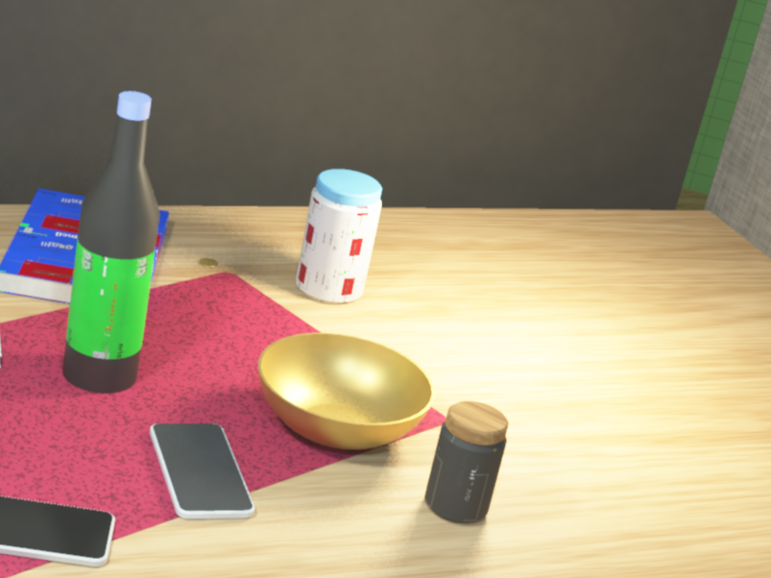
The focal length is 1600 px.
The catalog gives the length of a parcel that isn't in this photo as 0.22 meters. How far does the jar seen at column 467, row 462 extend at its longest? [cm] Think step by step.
Distance from the camera ≈ 149.4 cm
Edge pixels: (452, 521), (482, 402)
Size in pixels = √((482 − 452)² + (521 − 402)²) = 123 px
Real size = distance from the camera × size in pixels / focal length = 149.4 × 123 / 1600 = 11.5 cm
